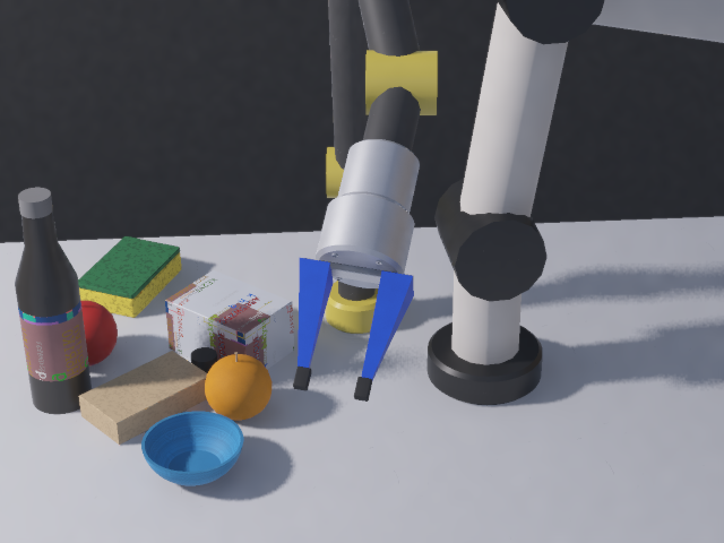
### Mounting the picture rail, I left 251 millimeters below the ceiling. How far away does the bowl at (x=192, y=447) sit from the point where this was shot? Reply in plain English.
Around 1418 millimeters.

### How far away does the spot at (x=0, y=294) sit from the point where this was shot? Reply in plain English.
Looks like 1671 millimeters.

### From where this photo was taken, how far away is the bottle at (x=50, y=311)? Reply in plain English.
I'd say 1414 millimeters.

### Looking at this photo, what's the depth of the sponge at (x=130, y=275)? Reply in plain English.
Its depth is about 1644 millimeters.

